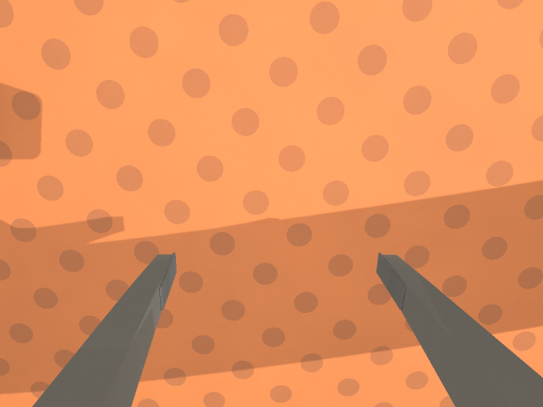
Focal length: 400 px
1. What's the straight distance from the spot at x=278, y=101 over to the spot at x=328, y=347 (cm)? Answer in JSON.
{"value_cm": 12.8}
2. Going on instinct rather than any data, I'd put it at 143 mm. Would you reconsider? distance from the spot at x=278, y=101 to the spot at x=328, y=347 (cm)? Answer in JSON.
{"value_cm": 12.8}
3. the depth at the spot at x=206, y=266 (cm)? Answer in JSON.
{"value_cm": 19.4}
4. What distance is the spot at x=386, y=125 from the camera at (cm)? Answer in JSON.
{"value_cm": 17.7}
